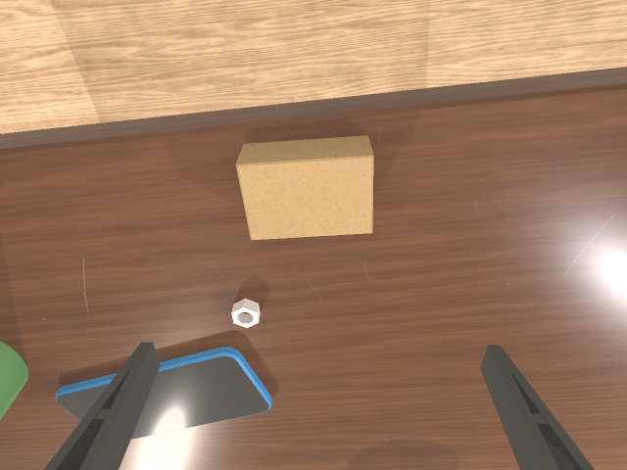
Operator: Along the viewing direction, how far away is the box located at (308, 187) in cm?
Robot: 18 cm
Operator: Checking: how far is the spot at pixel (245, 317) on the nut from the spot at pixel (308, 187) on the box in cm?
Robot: 11.7 cm
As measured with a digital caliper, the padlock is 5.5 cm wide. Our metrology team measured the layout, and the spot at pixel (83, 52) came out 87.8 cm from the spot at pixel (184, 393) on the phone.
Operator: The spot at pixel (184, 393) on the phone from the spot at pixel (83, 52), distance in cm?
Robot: 87.8 cm
